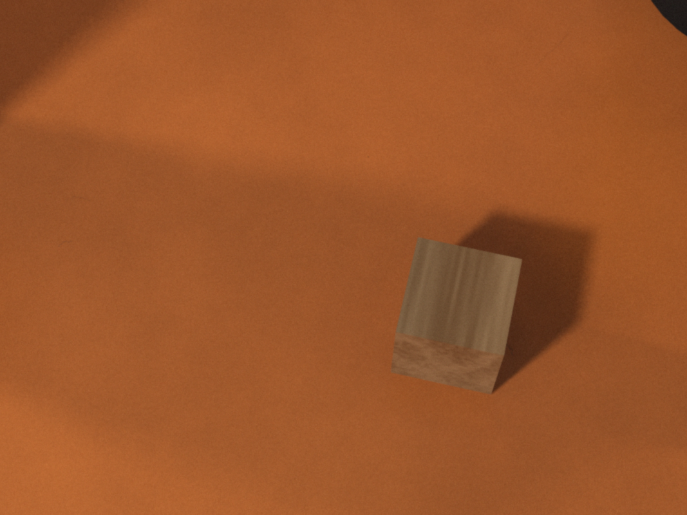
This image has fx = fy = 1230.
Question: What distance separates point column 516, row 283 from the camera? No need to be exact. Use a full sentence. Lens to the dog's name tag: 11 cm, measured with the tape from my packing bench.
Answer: Relative to the camera, point column 516, row 283 sits at a depth of 29 cm.

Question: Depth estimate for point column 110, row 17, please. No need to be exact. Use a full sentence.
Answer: The camera sees point column 110, row 17 at a depth of 36 cm.

